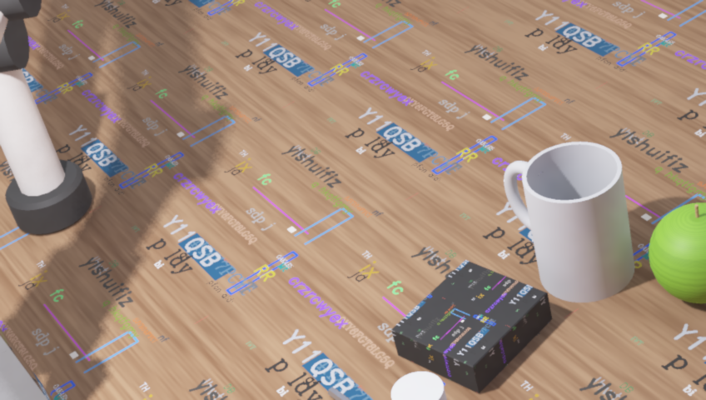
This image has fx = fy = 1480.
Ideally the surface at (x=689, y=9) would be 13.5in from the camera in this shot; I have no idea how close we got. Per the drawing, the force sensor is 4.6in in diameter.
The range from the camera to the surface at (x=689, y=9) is 53.7in.
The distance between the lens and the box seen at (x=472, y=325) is 41.4in.
